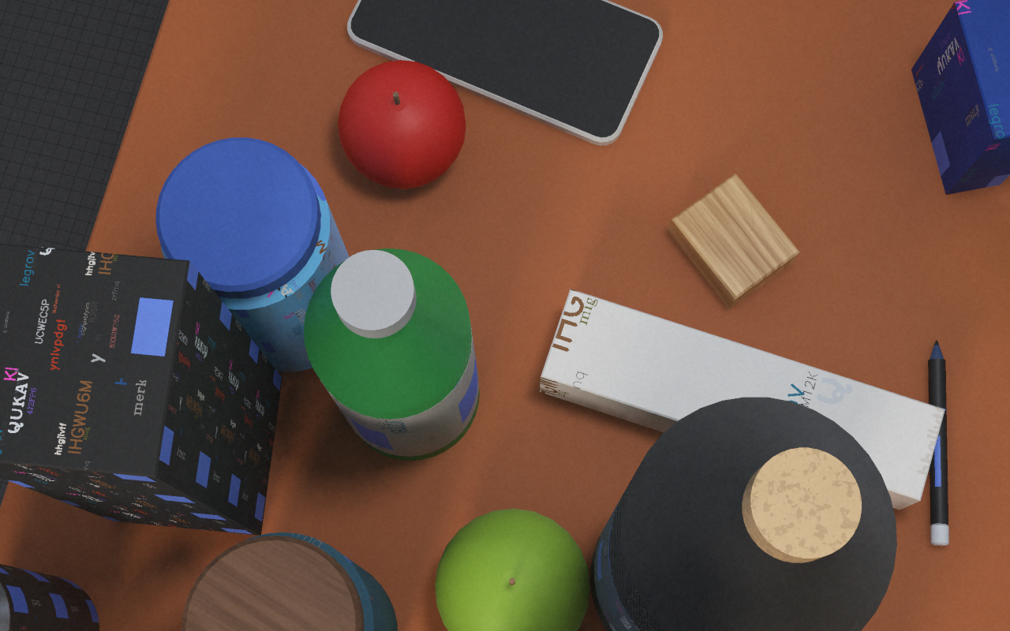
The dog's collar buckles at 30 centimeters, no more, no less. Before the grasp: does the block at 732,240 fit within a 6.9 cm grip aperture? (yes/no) Yes
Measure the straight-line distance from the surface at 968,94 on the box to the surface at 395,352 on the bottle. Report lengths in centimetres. They're about 31.3 cm apart.
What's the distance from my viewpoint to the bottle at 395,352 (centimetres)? 55.5 cm, roughly.
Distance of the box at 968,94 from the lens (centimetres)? Somewhere near 68.8 cm.
